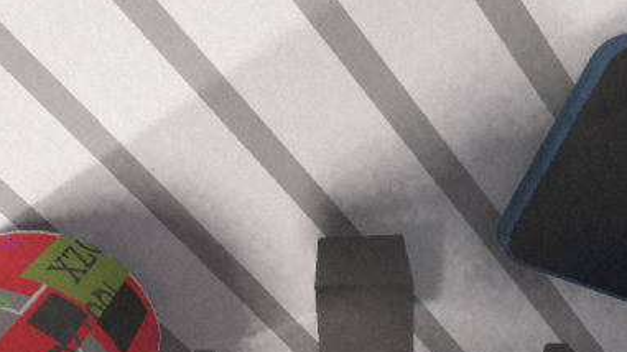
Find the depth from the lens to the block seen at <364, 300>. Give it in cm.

14.7 cm

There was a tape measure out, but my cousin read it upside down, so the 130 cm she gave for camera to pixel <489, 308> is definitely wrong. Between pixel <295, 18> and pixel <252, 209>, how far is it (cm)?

6.1 cm

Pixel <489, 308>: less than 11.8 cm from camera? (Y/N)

N

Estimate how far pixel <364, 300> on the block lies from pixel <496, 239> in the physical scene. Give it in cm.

5.2 cm

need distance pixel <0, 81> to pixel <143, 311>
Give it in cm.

8.2 cm

